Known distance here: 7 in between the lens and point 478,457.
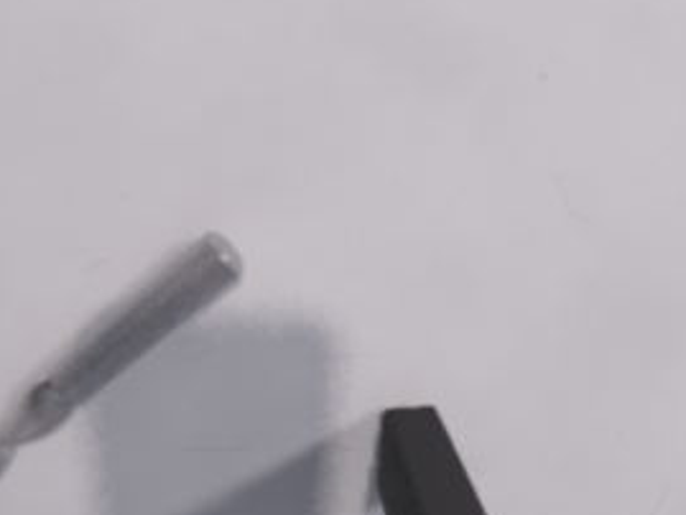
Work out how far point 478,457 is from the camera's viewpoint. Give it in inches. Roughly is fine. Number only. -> 7
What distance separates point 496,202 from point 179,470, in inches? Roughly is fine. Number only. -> 4
